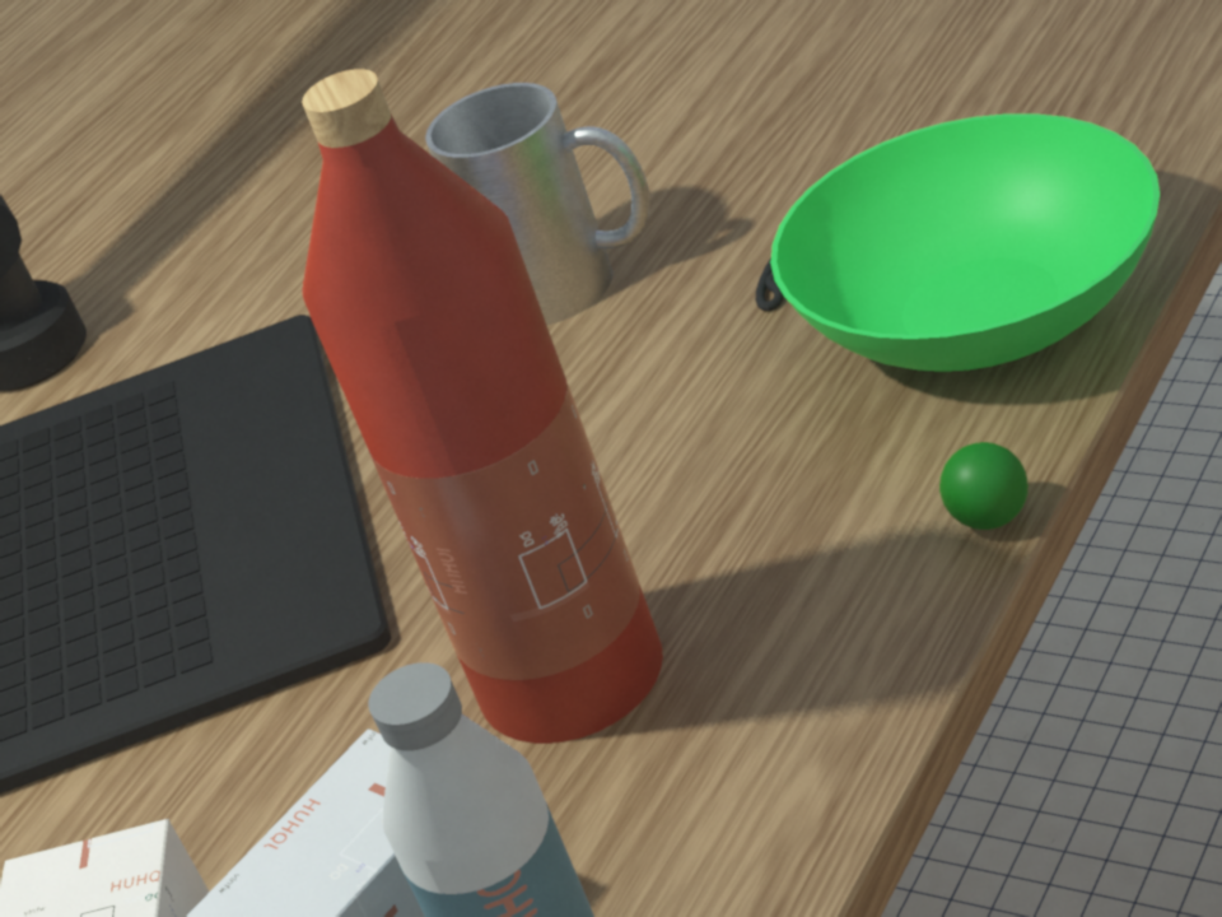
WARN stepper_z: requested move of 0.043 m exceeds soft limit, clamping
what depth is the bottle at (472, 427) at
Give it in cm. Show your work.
Actual size ≈ 8.6 cm
Endpoints: (364, 440), (561, 368)
Size in the image = √((561 - 364)² + (440 - 368)²) = 210 px
Focal length ≈ 2330 px
Distance from the camera = focal length × actual size / size in the image = 2330 × 8.6 / 210 = 95.4 cm
